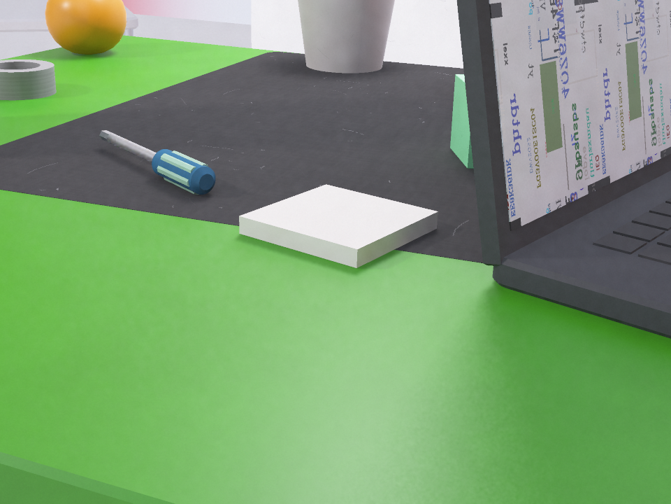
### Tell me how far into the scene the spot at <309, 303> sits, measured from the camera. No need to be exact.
0.35 m.

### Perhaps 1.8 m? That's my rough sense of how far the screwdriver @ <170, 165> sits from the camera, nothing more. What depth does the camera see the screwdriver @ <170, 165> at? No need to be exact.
0.48 m.

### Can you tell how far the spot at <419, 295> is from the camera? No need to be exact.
0.36 m.

